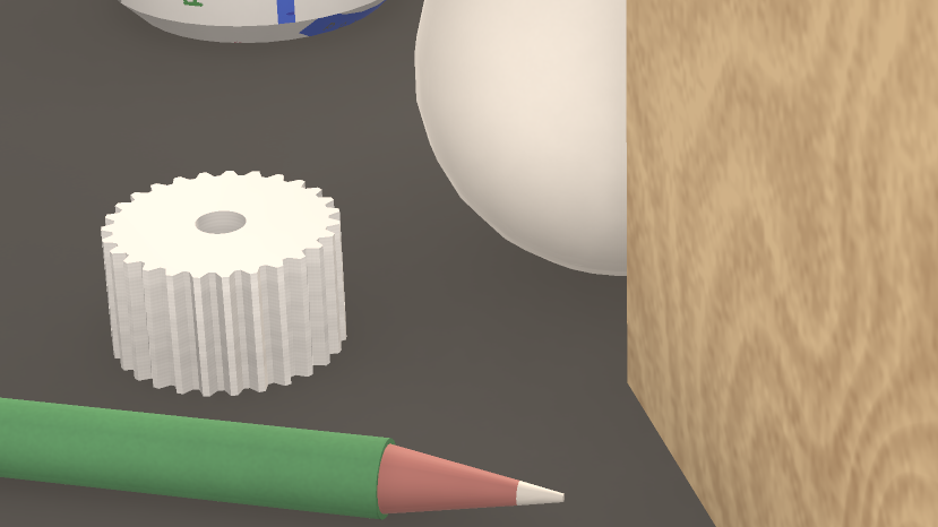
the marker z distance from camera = 40 cm
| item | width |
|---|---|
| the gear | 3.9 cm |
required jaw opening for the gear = 3.9 cm
